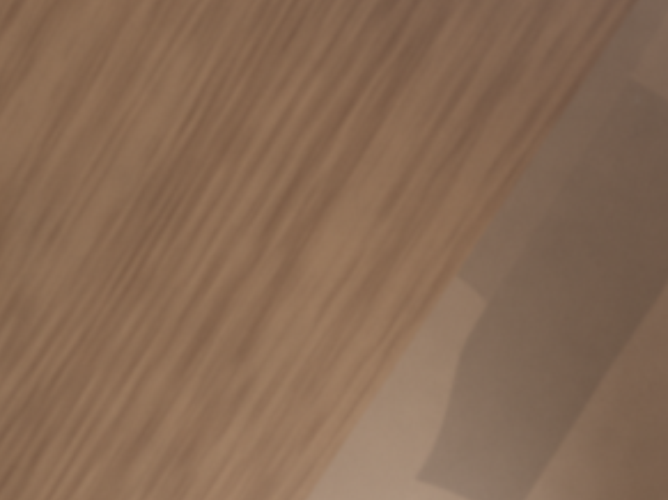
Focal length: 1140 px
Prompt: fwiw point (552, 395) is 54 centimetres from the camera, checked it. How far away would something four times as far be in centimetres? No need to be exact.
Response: 216 centimetres

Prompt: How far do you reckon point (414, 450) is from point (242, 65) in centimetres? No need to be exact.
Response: ~20 centimetres

